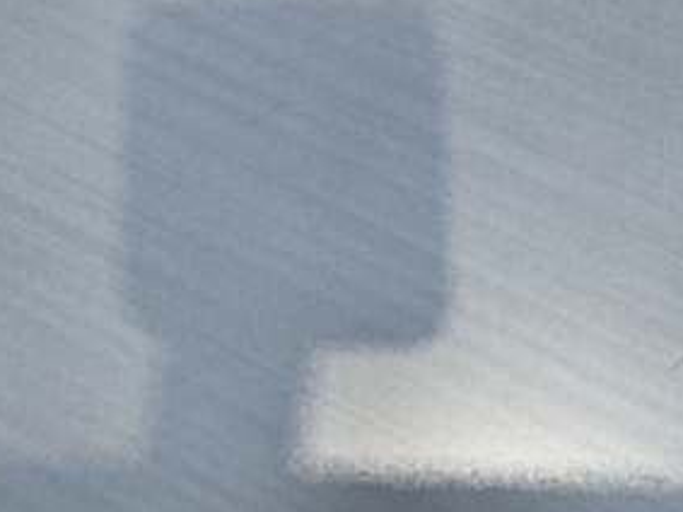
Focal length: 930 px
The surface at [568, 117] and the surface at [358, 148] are 2.3 centimeters apart.
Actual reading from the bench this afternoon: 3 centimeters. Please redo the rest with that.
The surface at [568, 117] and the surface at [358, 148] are 3 centimeters apart.
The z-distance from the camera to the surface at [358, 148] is 13.3 centimeters.
